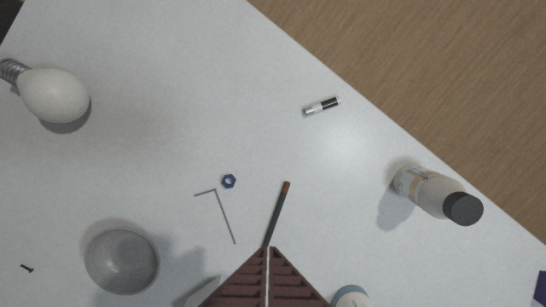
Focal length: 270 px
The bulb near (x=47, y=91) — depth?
~269 millimetres
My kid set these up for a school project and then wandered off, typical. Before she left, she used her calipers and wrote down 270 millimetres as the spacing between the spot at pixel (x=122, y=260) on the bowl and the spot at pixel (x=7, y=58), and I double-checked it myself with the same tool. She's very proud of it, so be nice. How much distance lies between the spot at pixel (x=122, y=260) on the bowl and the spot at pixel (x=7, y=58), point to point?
270 millimetres
